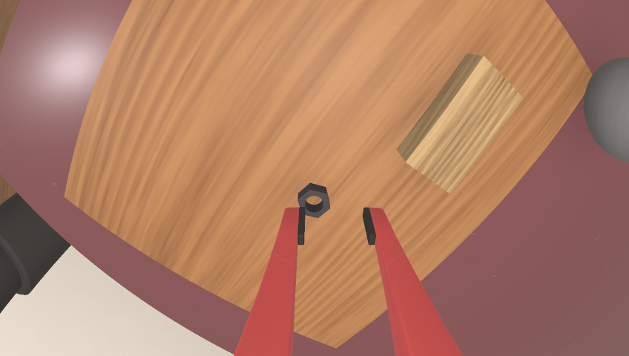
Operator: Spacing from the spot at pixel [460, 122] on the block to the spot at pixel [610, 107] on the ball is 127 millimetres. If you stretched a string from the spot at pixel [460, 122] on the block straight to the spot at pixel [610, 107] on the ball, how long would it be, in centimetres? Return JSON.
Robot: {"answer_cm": 12.7}
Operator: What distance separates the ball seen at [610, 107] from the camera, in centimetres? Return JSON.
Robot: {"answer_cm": 14.9}
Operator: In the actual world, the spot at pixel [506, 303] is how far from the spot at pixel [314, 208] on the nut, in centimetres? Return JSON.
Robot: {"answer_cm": 27.5}
